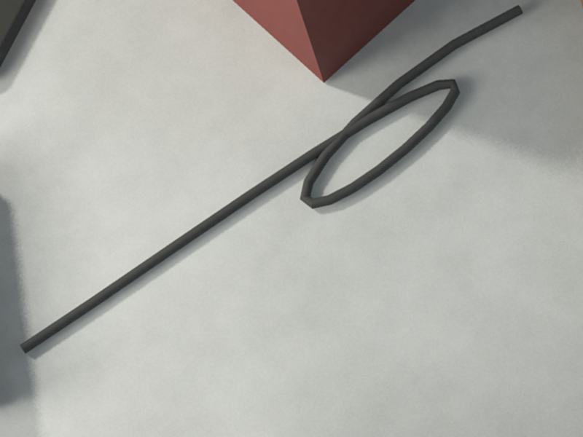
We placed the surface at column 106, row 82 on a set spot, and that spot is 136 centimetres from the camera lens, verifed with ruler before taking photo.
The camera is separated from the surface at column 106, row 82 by 136 centimetres.
